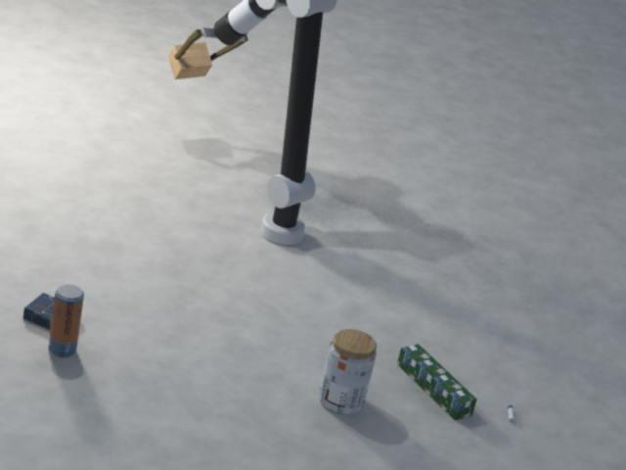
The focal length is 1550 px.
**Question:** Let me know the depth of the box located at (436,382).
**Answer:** ~2.99 m

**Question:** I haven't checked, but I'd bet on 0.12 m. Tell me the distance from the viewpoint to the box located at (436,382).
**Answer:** ~2.99 m

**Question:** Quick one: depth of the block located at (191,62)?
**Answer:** ~3.51 m

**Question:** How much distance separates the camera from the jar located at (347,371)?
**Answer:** ~2.86 m

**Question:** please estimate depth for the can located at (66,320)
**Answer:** ~2.85 m

